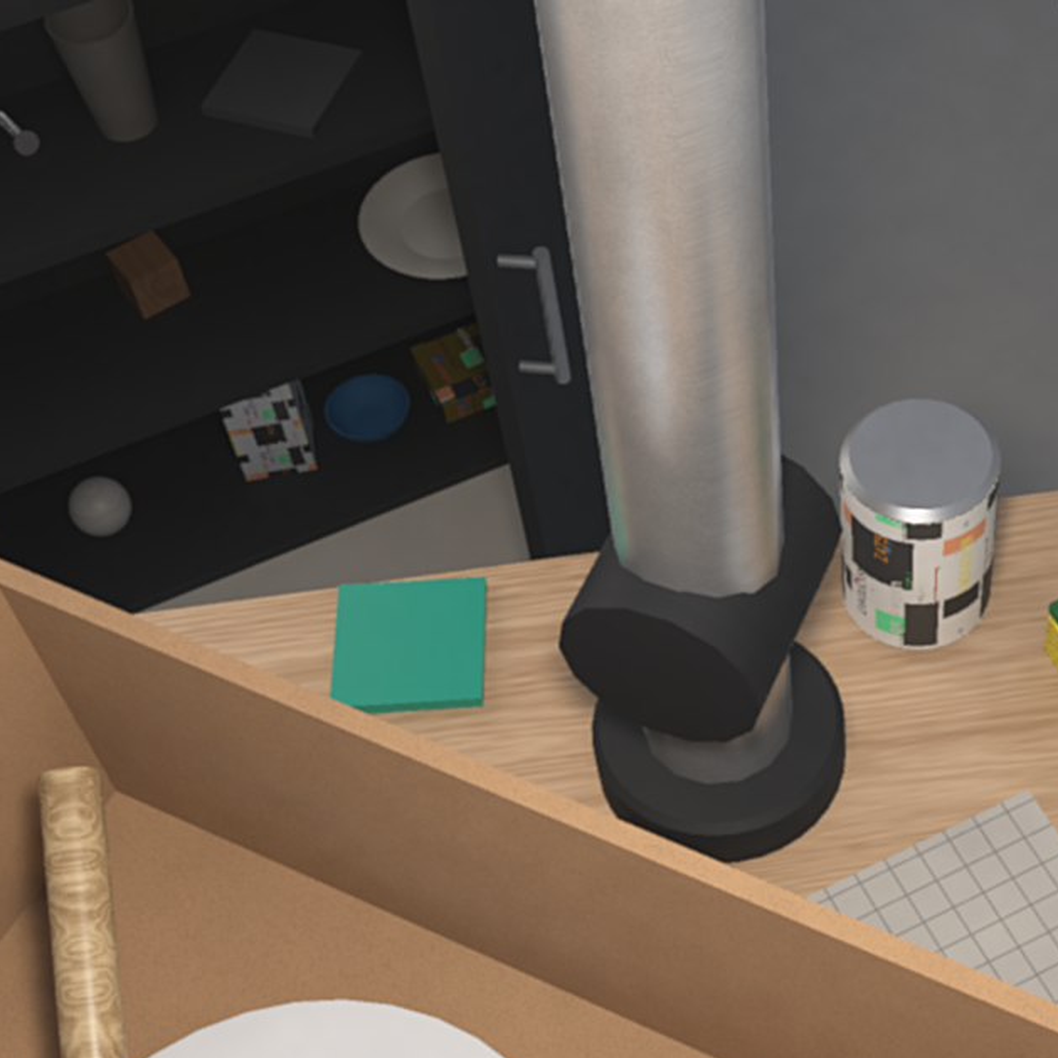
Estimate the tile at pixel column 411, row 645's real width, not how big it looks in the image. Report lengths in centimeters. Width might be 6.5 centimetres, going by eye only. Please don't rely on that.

roughly 7.4 centimetres

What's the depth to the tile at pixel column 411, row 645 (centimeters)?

roughly 104.8 centimetres

